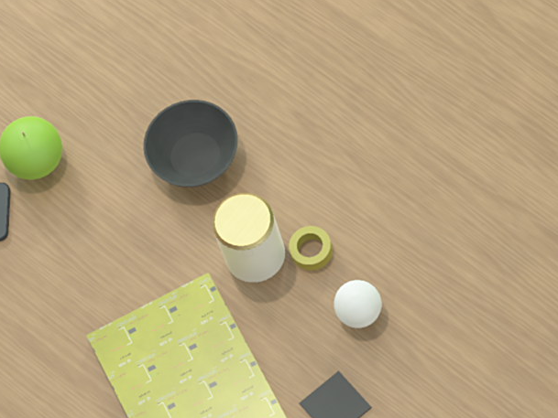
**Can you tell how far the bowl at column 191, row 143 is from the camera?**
Its depth is about 382 cm.

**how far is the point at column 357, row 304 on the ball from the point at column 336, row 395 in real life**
Around 11 cm, point to point.

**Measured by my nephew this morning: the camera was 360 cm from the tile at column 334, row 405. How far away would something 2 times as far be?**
It works out to 720 cm.

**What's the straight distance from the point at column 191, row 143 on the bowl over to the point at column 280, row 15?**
I get 20 cm.

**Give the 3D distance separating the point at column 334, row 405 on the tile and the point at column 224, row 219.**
I get 25 cm.

